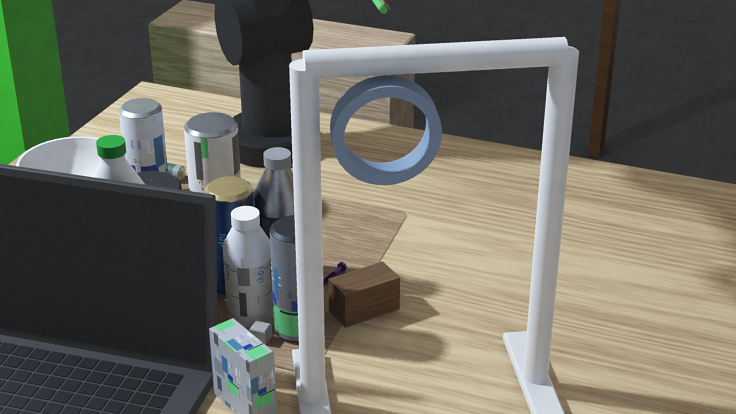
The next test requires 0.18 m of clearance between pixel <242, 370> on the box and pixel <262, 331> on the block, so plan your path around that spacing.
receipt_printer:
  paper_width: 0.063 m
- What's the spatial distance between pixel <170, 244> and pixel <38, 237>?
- Between pixel <170, 244> and pixel <38, 237>, the distance is 0.147 m.
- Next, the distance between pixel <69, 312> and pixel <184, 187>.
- Taking depth into account, pixel <69, 312> and pixel <184, 187> are 0.37 m apart.
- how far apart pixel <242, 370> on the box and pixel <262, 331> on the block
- Straight-line distance, pixel <242, 370> on the box to pixel <262, 331> on the block: 0.137 m.
